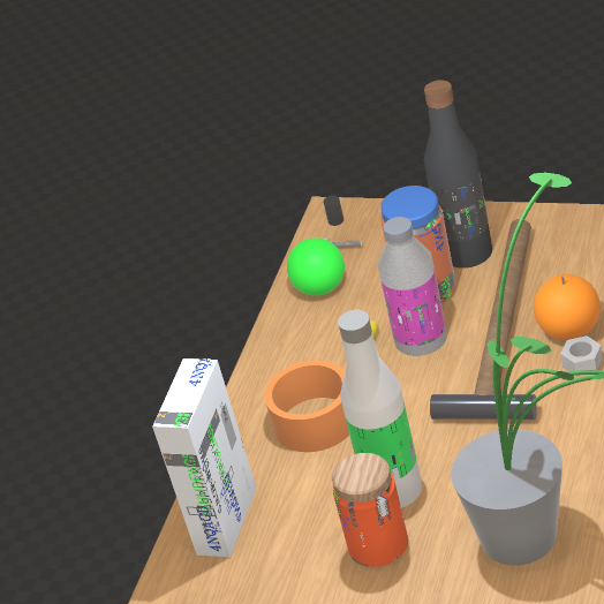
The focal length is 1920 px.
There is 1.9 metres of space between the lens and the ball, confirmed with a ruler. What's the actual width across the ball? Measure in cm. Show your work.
Distance from the camera ≈ 190.0 cm (your figure)
Edges: (287, 266), (344, 266)
Size in pixels = 344 - 287 = 57 px
True size = distance from the camera * size in pixels / focal length = 190.0 * 57 / 1920 = 5.6 cm
